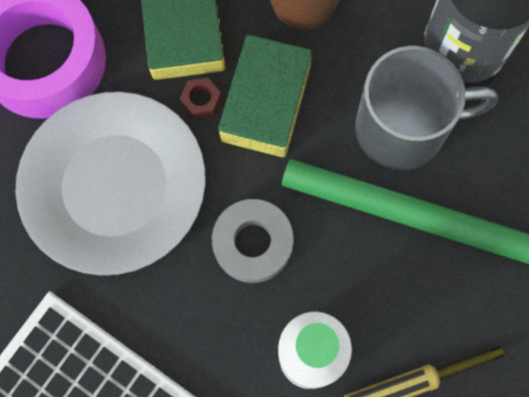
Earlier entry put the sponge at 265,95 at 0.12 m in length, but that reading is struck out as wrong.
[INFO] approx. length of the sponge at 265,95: 0.1 m
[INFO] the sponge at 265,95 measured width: 0.06 m
